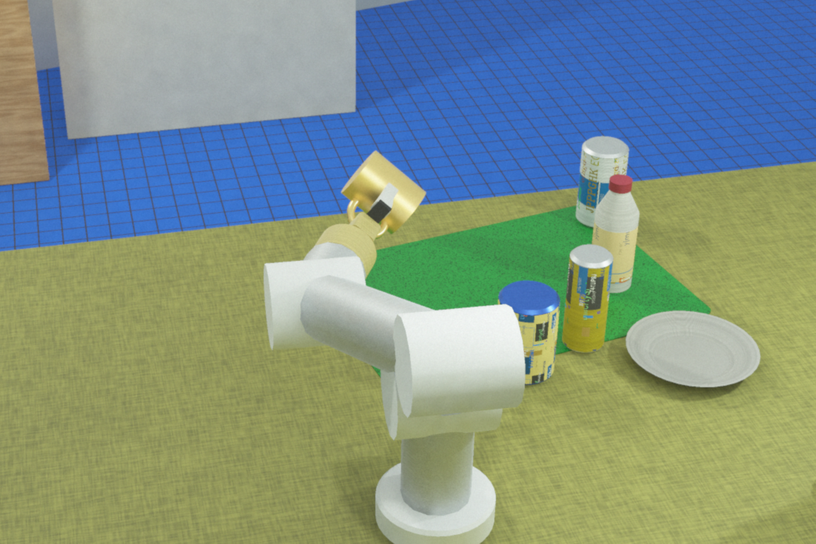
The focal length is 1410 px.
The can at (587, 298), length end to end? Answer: 14 centimetres.
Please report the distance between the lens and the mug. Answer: 176 centimetres.
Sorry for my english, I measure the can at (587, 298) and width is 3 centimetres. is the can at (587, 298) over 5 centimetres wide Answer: No.
